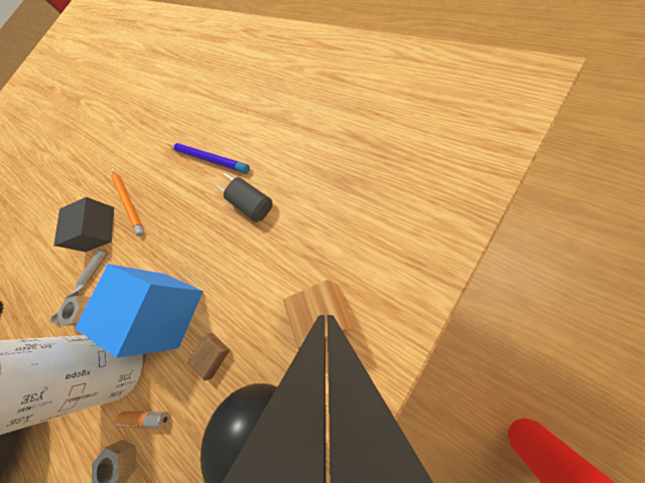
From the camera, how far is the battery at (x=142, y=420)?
190 mm

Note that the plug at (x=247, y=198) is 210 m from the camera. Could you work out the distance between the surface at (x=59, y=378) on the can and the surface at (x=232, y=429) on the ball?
126 mm

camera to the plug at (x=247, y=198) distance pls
I think there's been a mix-up: it looks like 210 mm, not 210 m.

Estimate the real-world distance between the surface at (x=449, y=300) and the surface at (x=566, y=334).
724 mm

